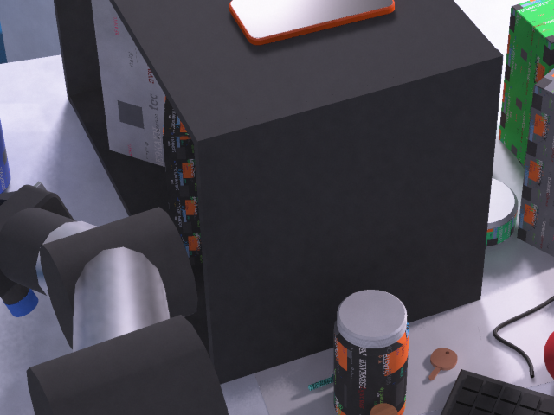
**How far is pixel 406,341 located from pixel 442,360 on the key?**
5.2 inches

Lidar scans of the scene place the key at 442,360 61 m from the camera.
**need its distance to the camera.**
About 61 inches, going by the photo. Is 61 m a typo?

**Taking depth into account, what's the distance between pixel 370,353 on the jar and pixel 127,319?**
15.4 inches

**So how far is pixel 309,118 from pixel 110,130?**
18.1 inches

